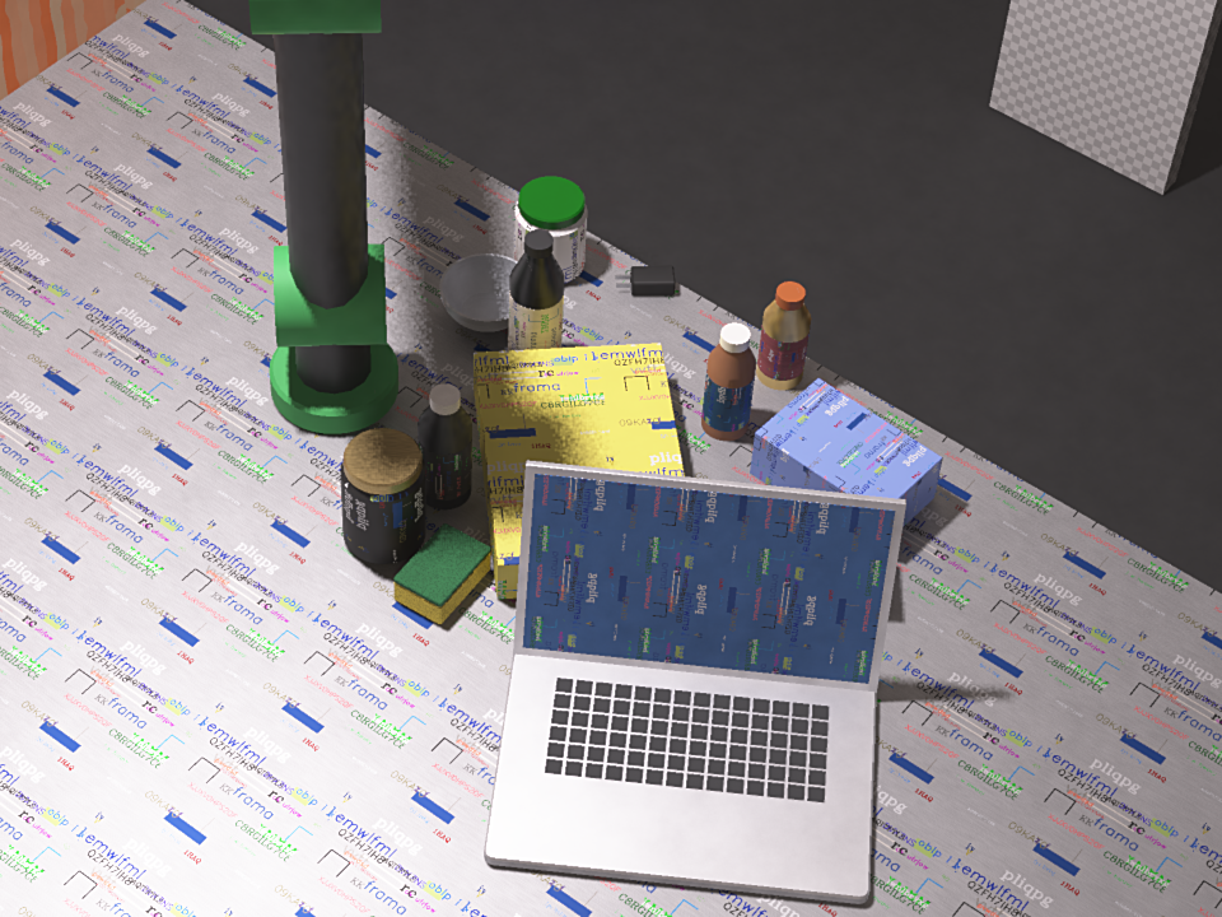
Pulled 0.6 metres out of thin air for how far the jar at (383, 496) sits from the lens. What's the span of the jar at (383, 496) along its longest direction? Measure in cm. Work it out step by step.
Depth ≈ 262.2 cm
Edges: (381, 428), (385, 563)
Apparent size = √((385 - 381)² + (563 - 428)²) = 135 px
Focal length ≈ 2660 px
Real size = depth · apparent size / focal length = 262.2 · 135 / 2660 = 13.3 cm
